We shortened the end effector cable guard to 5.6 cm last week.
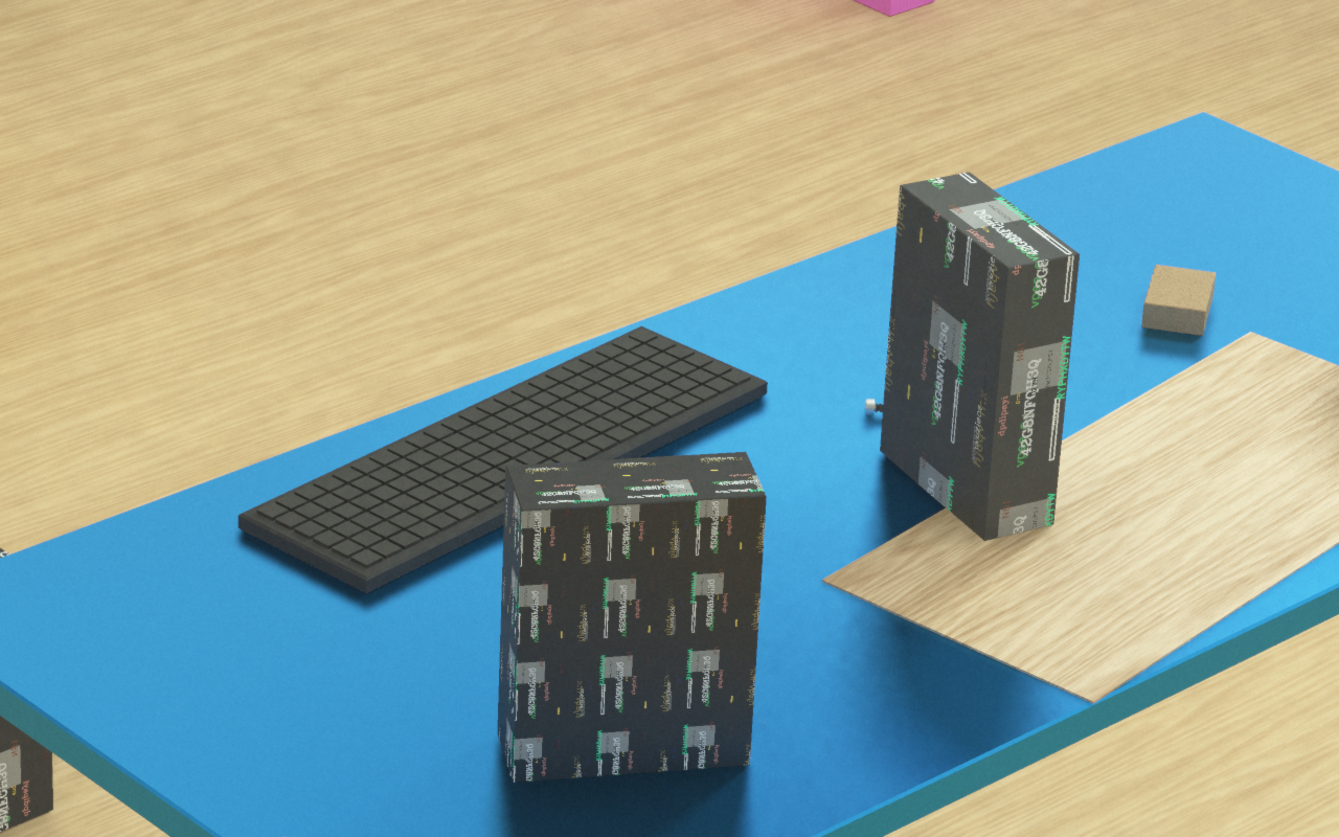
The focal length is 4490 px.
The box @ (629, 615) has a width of 17 cm.
